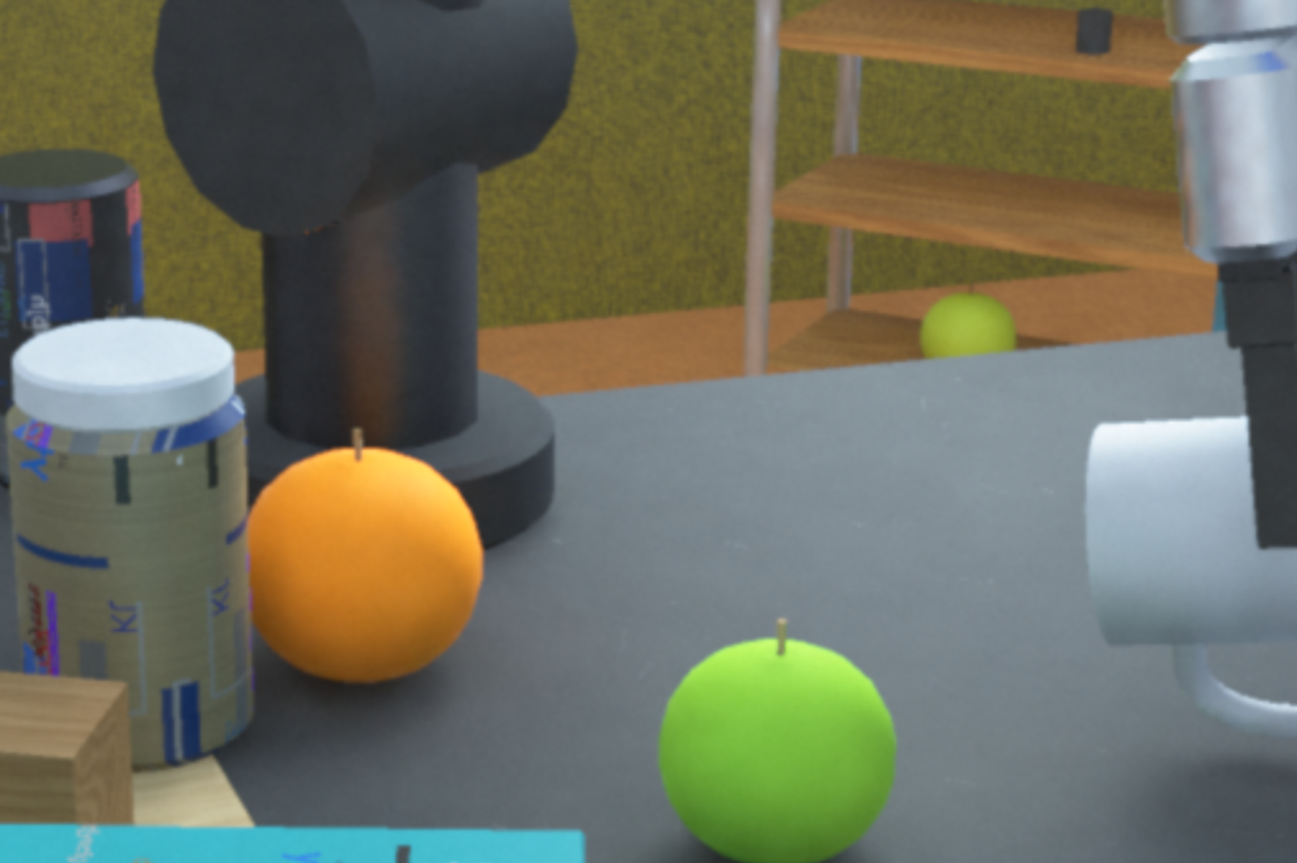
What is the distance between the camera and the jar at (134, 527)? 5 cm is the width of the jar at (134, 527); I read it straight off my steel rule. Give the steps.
Actual size = 5.0 cm (as stated)
Opposite edges: (16, 552), (247, 539)
Size in the image = √((247 - 16)² + (552 - 539)²) = 231 px
Focal length ≈ 2840 px
Distance = focal length × actual size / size in the image = 2840 × 5.0 / 231 = 61.5 cm
